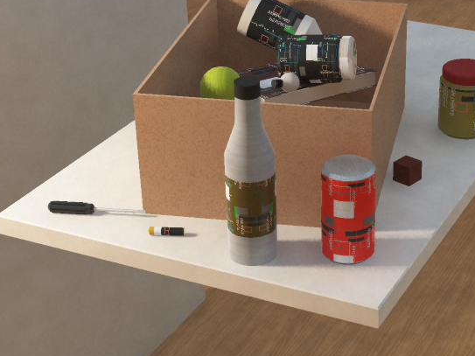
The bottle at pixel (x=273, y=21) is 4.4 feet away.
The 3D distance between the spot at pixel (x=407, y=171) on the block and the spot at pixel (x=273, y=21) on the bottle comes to 0.8 feet.
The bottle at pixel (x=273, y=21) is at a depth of 4.4 feet.
